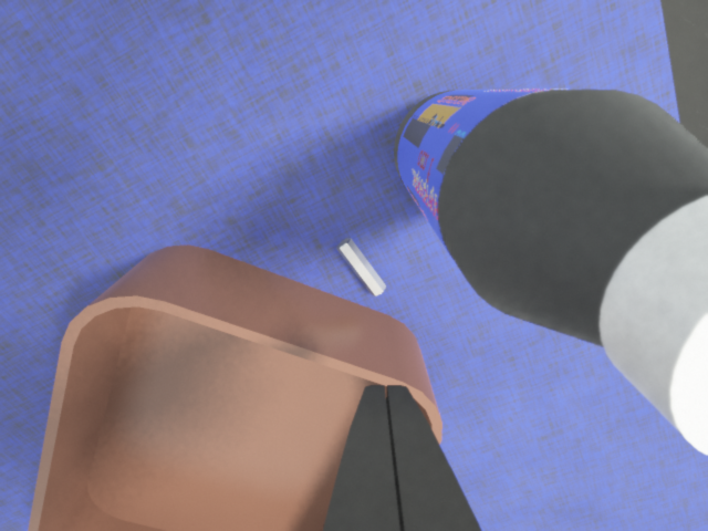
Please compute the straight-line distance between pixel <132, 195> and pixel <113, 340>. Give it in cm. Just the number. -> 7.4
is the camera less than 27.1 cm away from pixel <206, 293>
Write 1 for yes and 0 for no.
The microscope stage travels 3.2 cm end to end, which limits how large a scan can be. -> 1
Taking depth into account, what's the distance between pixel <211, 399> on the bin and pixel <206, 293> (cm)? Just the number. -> 9.9
